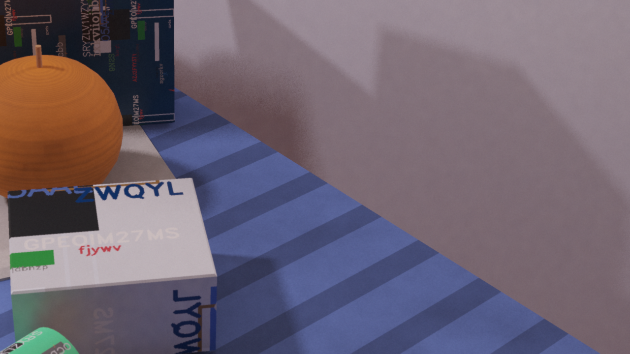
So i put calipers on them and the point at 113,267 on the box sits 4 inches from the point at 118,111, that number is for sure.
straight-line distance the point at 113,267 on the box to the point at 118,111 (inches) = 4
